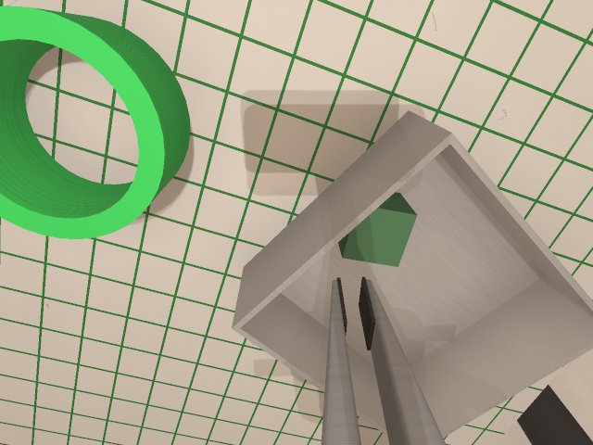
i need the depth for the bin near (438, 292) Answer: approx. 10 inches
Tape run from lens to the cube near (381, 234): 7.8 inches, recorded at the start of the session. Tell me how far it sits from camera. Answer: 7.8 inches
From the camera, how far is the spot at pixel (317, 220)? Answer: approx. 7.9 inches
